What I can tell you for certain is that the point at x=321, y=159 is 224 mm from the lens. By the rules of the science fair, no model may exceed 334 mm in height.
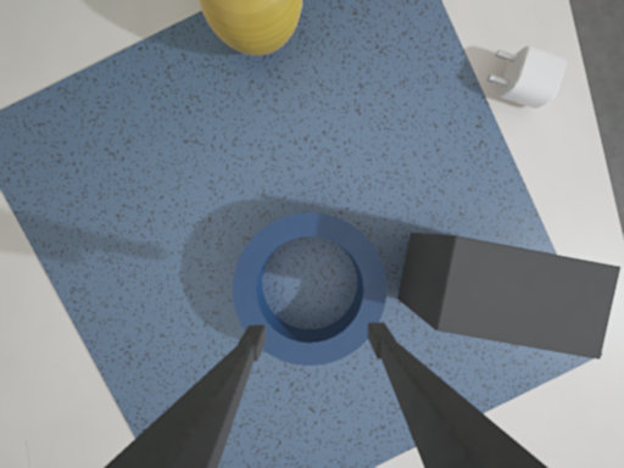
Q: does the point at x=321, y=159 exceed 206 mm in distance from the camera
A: Yes.
